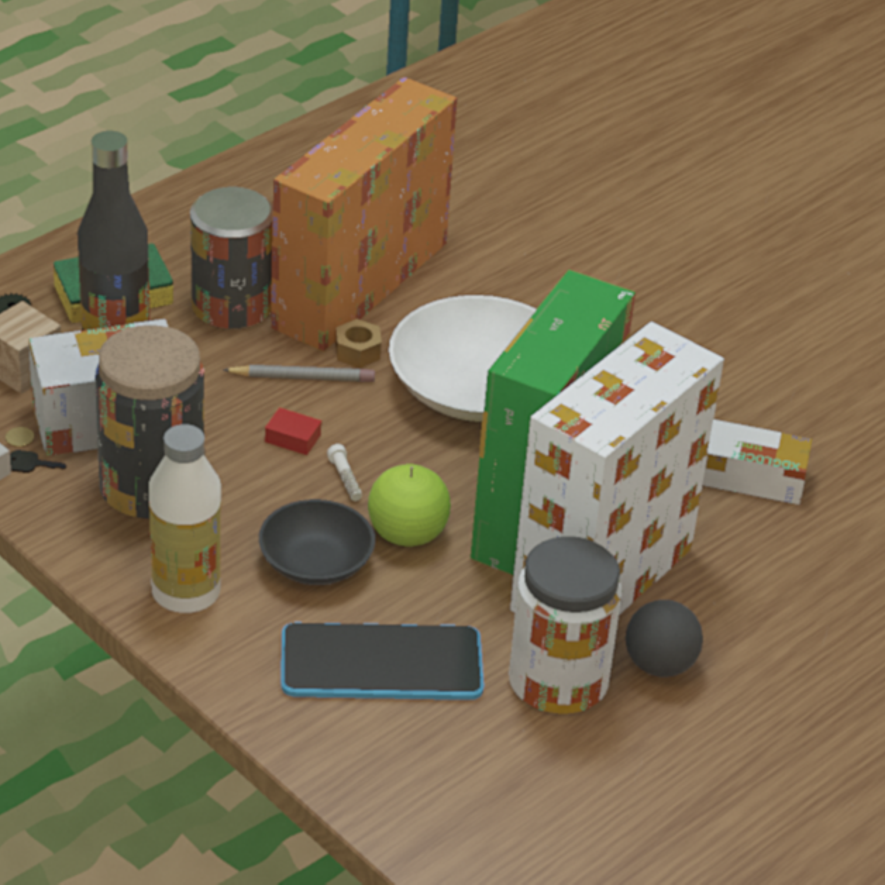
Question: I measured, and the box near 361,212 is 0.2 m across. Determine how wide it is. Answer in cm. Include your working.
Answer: Actual size: about 20.0 cm (from the question)
So the width is 20.0 cm.
